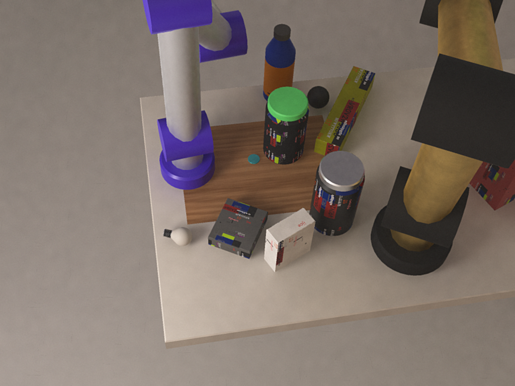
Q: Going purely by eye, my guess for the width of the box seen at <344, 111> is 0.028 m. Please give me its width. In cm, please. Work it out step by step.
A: Distance from the camera ≈ 128.5 cm
Edges: (332, 106), (356, 118)
Size in the image = sqrt((356 - 332)^2 + (118 - 106)^2) = 27 px
Focal length ≈ 690 px
Physical size = distance from the camera * size in the image / focal length = 128.5 * 27 / 690 = 5.0 cm
